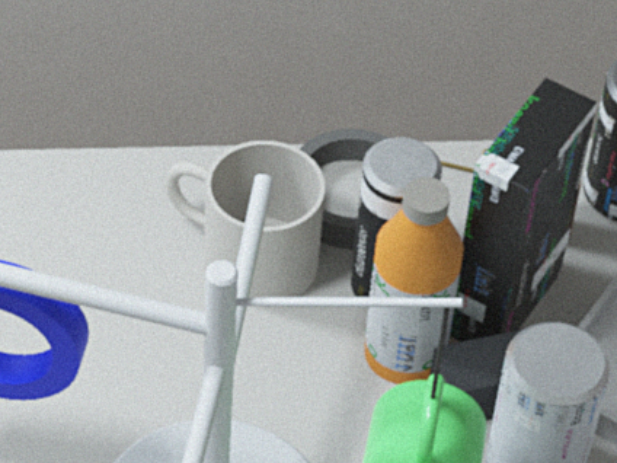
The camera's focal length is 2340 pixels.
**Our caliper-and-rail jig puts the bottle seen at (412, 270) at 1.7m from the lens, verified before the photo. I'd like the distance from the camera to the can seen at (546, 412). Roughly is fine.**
1.6m.

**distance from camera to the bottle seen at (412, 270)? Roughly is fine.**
1.7m.

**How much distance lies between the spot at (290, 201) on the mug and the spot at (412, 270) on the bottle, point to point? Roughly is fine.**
0.2m.

